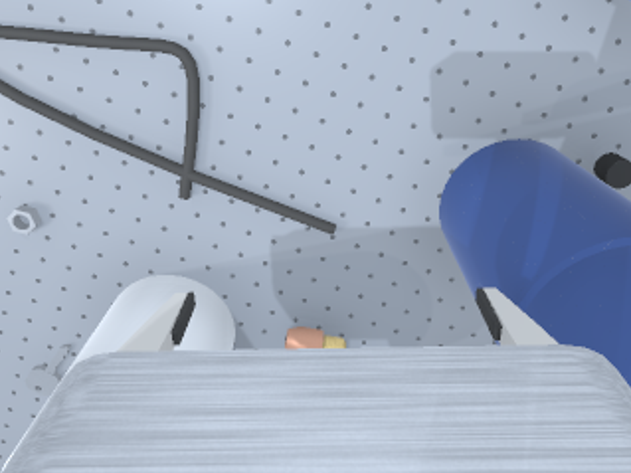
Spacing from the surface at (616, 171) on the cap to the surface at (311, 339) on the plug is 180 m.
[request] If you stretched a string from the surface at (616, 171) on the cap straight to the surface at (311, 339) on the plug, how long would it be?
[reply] About 180mm, going by the photo. Is 180 m a typo?
